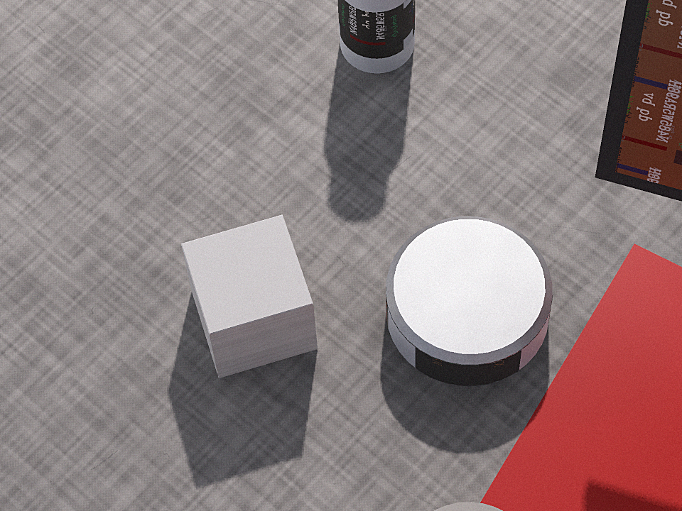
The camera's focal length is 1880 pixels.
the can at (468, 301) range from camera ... 37.5 inches
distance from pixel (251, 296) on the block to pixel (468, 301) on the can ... 4.3 inches
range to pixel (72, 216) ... 40.3 inches
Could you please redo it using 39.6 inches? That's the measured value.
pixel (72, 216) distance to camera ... 39.6 inches
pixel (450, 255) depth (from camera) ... 37.4 inches
